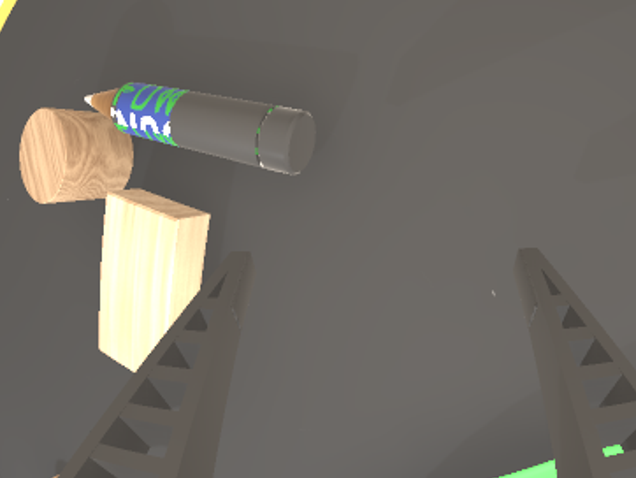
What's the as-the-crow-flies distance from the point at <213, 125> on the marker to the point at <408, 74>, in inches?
2.3
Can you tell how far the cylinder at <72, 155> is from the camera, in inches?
5.5
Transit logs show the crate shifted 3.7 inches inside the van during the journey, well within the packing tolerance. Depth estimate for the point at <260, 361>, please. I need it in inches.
6.2
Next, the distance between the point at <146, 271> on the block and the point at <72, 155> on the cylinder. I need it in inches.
1.8
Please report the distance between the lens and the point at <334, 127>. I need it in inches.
5.2
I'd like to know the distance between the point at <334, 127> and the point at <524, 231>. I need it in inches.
2.5
